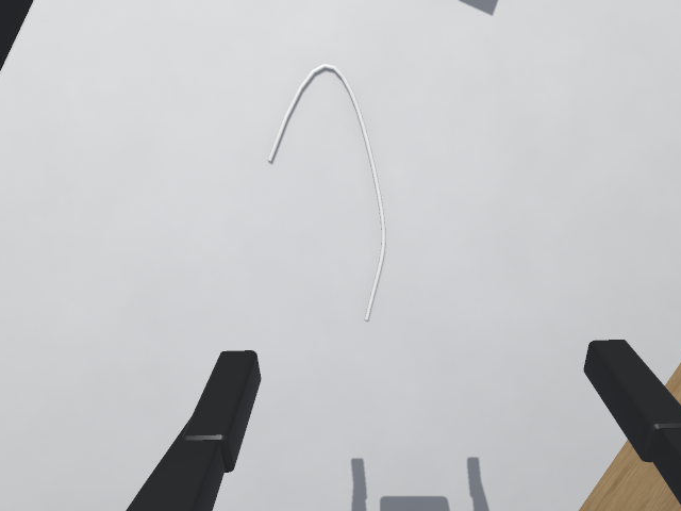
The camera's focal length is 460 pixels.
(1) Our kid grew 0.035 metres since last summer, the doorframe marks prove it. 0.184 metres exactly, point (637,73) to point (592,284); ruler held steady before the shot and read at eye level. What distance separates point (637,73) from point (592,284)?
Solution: 0.184 metres
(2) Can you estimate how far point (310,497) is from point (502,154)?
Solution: About 0.352 metres
